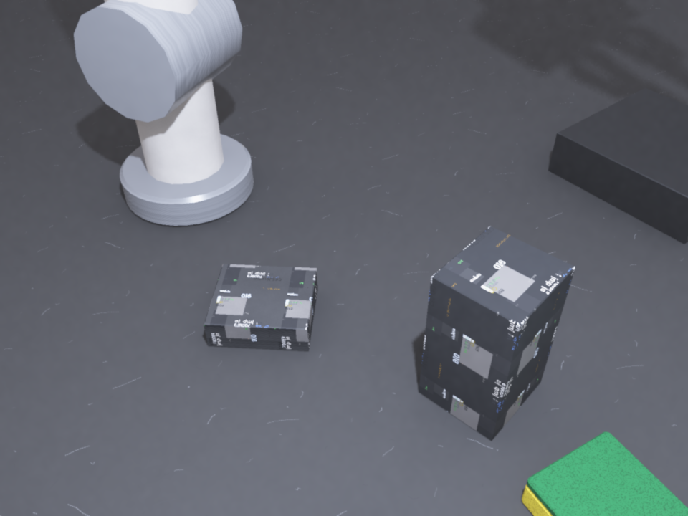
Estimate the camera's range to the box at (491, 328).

~419 mm

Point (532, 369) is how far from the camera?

~479 mm

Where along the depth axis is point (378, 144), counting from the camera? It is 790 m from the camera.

I think there's been a mix-up: it looks like 791 mm, not 790 m.

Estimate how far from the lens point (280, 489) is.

~455 mm

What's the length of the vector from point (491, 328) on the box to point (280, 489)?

~182 mm

